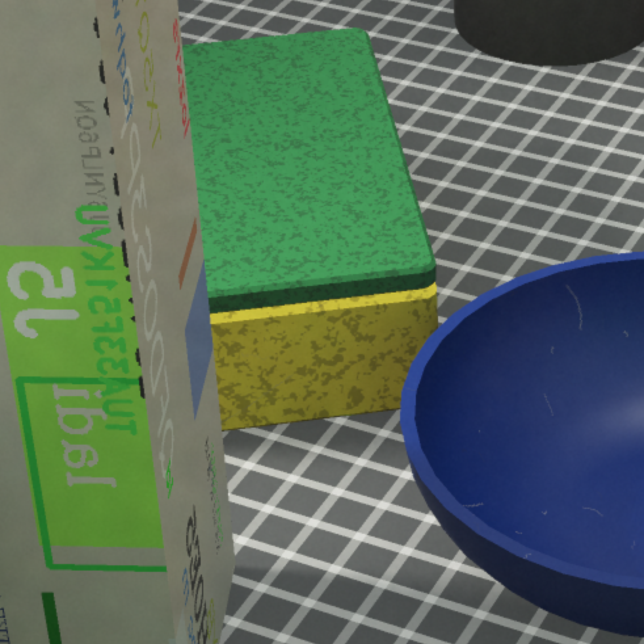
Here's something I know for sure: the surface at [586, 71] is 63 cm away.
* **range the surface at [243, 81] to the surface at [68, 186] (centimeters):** 21.3
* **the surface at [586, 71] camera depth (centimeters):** 63
